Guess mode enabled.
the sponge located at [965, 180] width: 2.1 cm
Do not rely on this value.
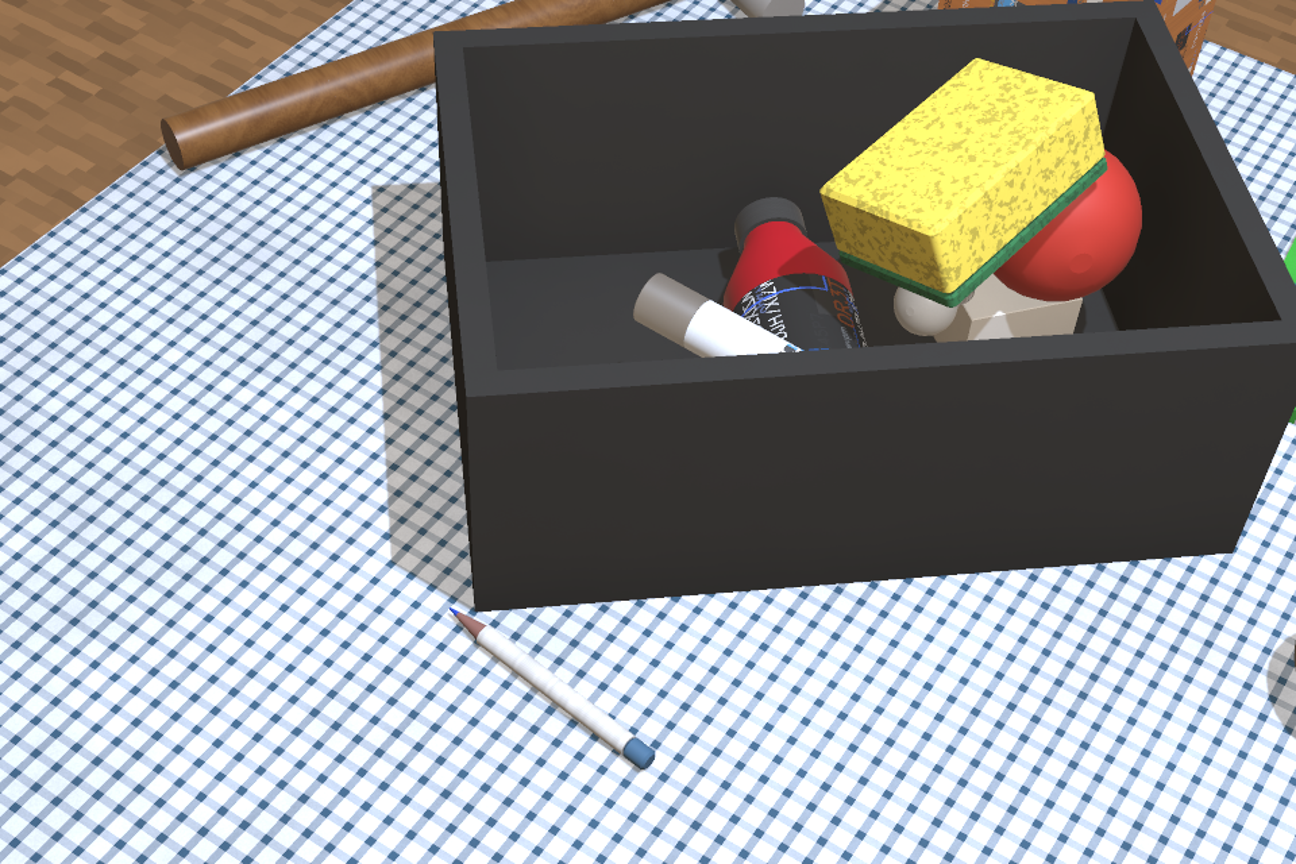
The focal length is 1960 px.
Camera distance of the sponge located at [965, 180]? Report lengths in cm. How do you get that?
Real span ~ 6.8 cm
Edge pixels: (911, 112), (1023, 243)
Apparent span = sqrt((1023 - 911)**2 + (243 - 112)**2) = 172 px
Distance from the camera = focal length * real span / apparent span = 1960 * 6.8 / 172 = 77.5 cm
